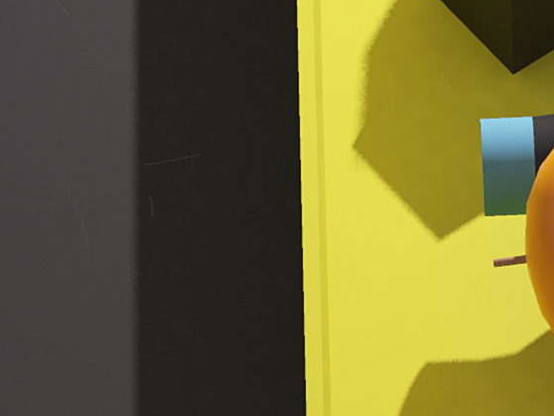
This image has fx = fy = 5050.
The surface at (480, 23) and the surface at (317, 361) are 0.6 feet apart.
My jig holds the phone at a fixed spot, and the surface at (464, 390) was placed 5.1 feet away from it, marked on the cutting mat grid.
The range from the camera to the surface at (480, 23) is 5.3 feet.
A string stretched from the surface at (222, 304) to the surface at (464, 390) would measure 0.3 feet.
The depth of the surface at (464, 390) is 5.1 feet.
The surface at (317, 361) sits 4.8 feet from the camera.
